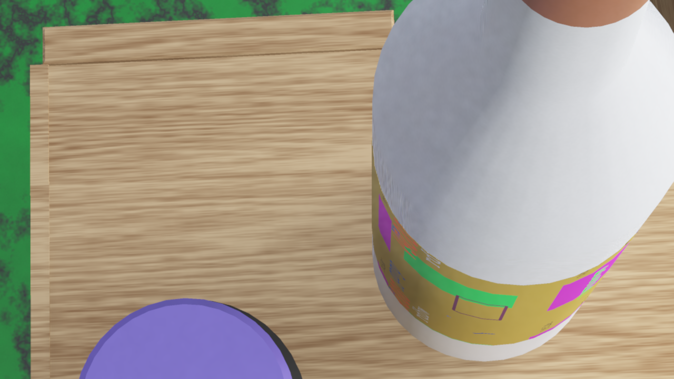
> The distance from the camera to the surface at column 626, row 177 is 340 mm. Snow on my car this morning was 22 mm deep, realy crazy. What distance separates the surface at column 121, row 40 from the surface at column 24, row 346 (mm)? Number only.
502
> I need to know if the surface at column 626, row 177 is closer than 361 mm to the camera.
yes
